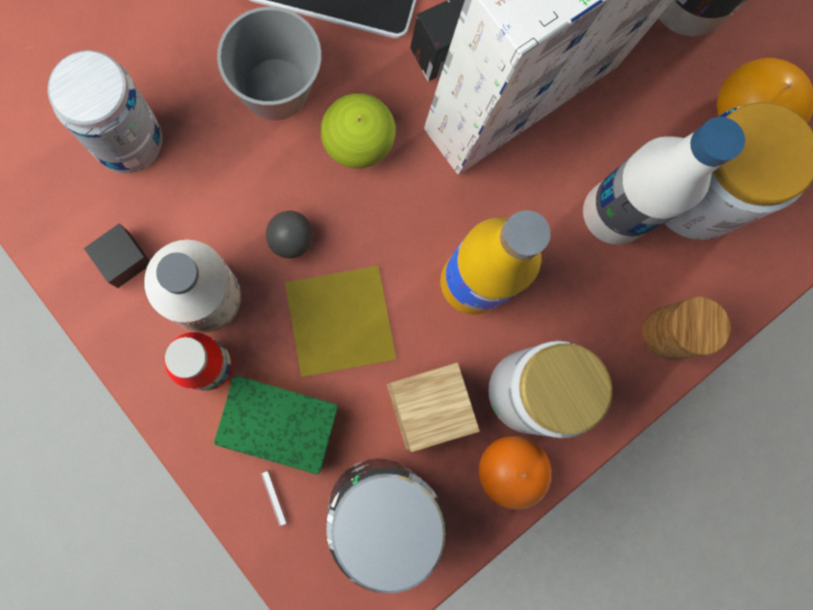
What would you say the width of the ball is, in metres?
About 0.041 m.
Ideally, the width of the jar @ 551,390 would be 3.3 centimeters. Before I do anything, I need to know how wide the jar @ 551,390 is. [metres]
About 0.072 m.
